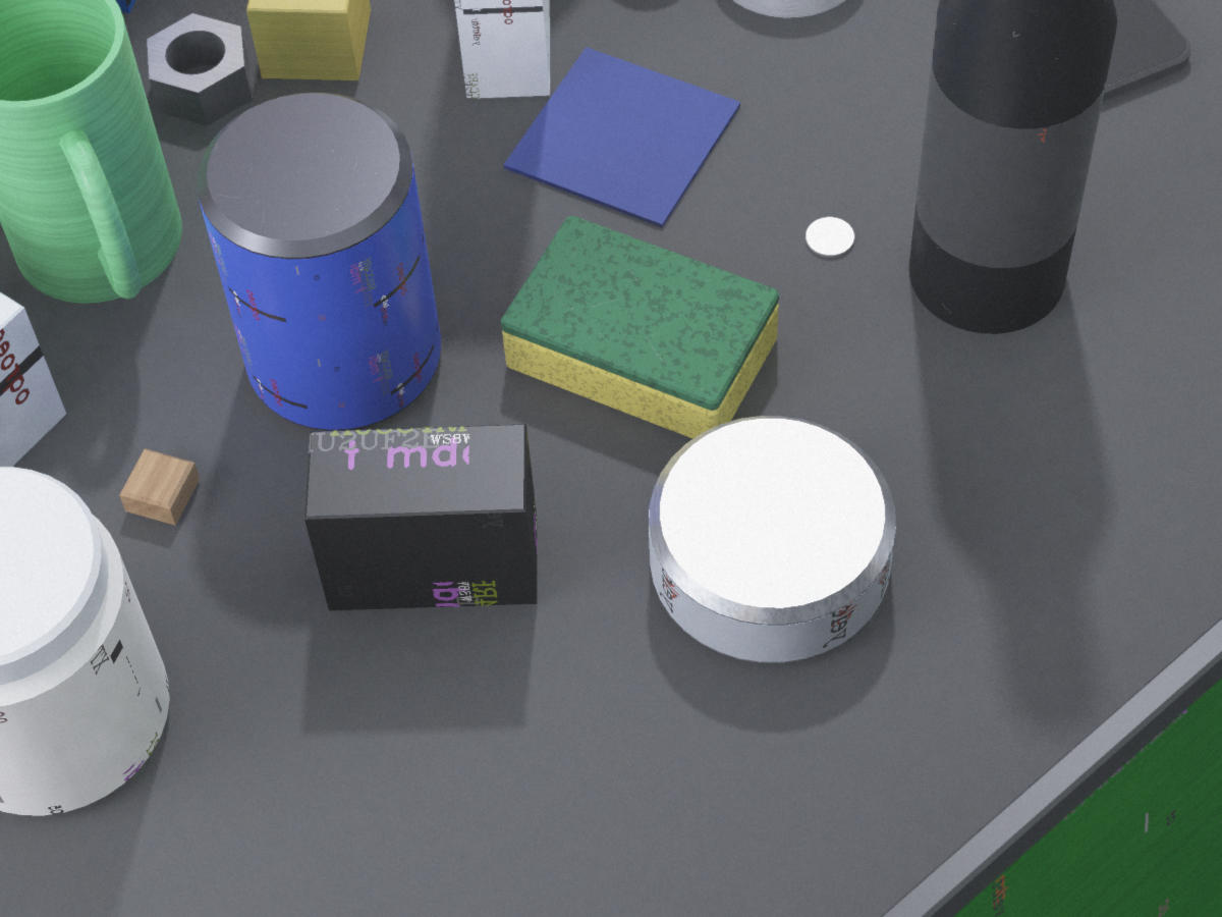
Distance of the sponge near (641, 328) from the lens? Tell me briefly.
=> Maybe 86 cm.
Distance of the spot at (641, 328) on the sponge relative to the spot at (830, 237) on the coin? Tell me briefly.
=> approx 10 cm
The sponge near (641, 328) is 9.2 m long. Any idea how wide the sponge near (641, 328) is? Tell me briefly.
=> The sponge near (641, 328): about 6.3 cm.
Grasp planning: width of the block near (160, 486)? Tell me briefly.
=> 2.2 cm or so.
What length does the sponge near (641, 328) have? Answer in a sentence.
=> 9.2 m can't be right. It looks like about 9.2 cm.
